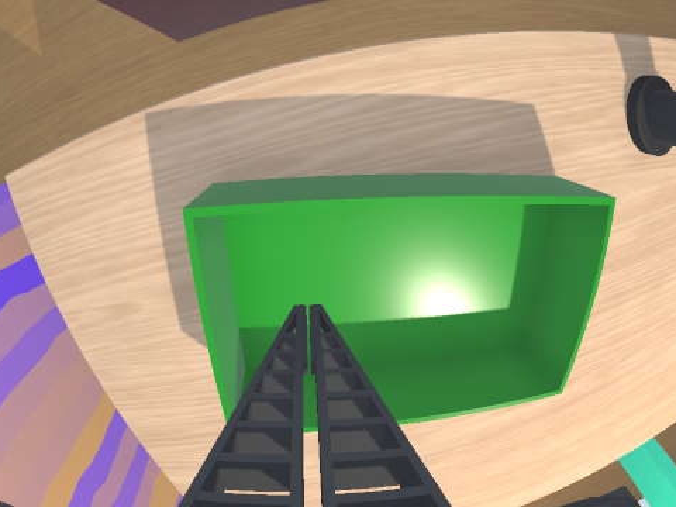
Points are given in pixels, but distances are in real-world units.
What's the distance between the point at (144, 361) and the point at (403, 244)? 0.29 m.
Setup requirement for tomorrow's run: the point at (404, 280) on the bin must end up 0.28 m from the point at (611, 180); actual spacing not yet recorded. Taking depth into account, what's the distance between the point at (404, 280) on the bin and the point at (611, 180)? 0.26 m.
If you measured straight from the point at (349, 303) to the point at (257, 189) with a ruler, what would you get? 0.14 m.
